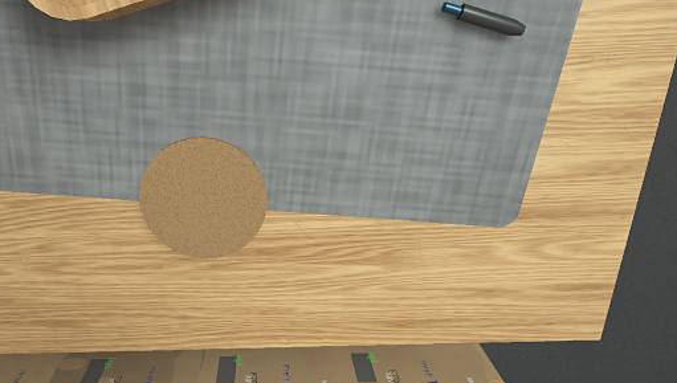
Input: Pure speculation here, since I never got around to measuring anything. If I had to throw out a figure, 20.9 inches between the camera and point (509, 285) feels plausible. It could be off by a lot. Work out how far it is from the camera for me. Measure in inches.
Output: 15
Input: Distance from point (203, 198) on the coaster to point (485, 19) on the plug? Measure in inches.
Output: 8.1
